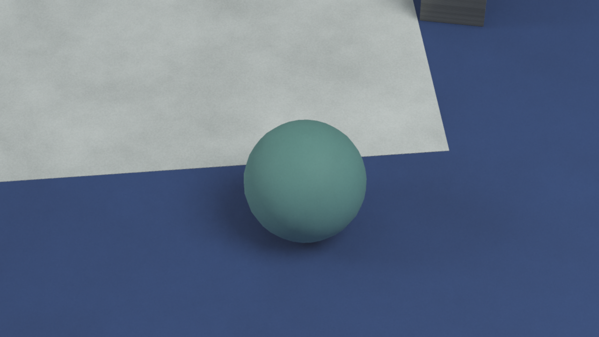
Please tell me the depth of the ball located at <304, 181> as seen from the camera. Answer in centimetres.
93.6 centimetres.

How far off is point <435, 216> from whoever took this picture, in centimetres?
99 centimetres.

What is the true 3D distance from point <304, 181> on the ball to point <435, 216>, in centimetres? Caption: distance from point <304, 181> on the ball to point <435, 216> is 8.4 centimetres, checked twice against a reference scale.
8.4 centimetres.

